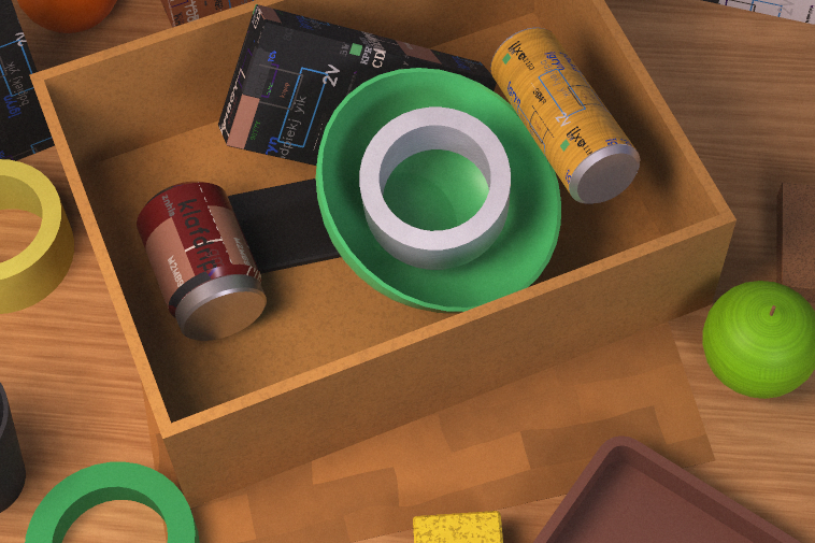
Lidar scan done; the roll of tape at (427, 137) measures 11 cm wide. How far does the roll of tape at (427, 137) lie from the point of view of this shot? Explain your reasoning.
Real size = 11.0 cm (given)
Opposite edges: (360, 188), (510, 188)
Size in the image = 510 − 360 = 150 px
Focal length ≈ 1650 px
Depth = focal length × real size ÷ size in the image = 1650 × 11.0 ÷ 150 = 121.0 cm
